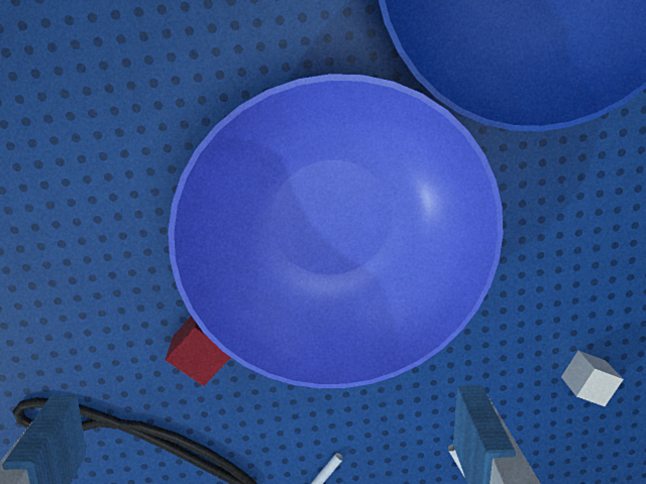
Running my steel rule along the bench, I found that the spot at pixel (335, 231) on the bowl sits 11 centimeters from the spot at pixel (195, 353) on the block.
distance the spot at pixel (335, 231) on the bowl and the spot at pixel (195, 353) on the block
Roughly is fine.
It comes to 11 centimeters.
